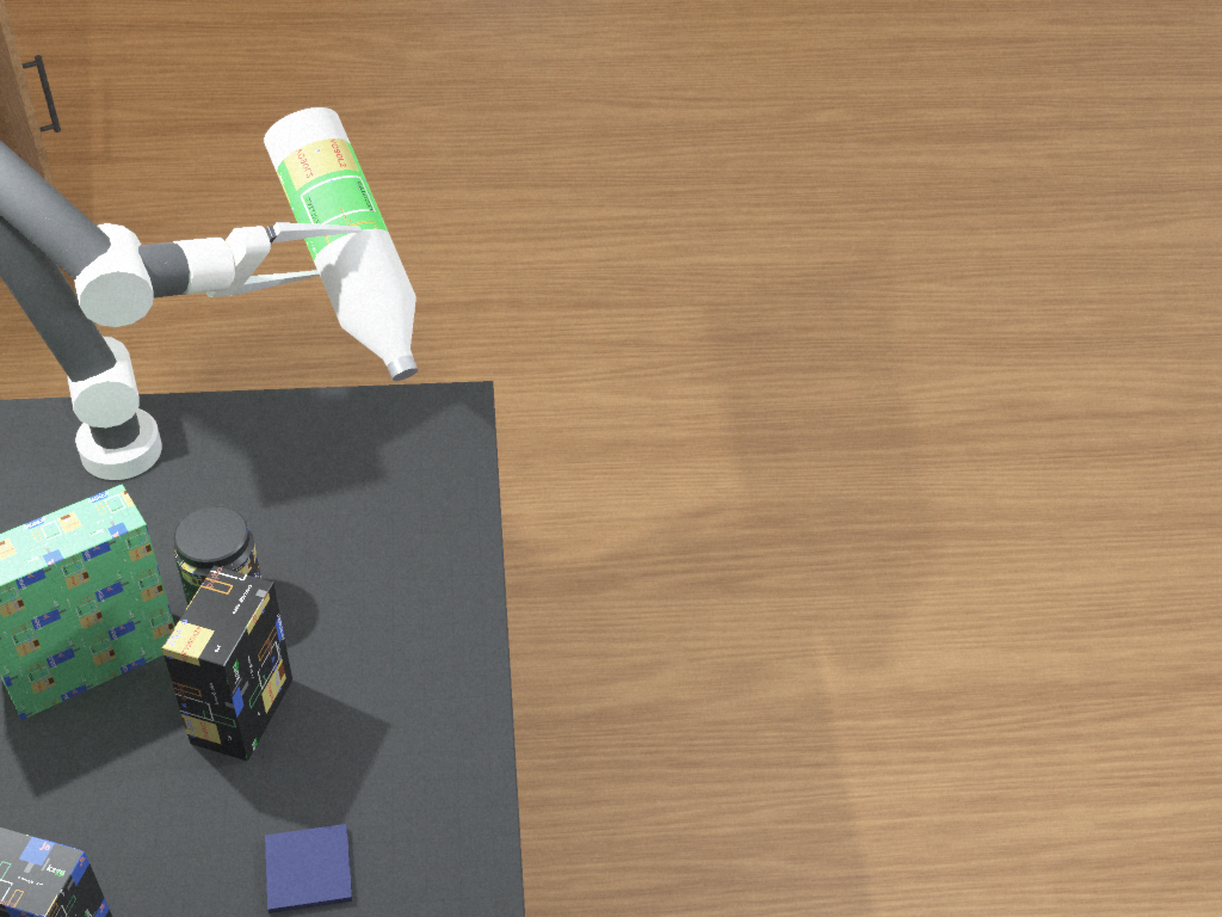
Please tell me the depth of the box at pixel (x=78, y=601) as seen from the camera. Around 1.48 m
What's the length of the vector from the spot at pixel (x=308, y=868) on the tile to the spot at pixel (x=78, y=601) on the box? Around 0.34 m
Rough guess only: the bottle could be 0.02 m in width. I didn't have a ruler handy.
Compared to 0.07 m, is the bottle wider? Yes
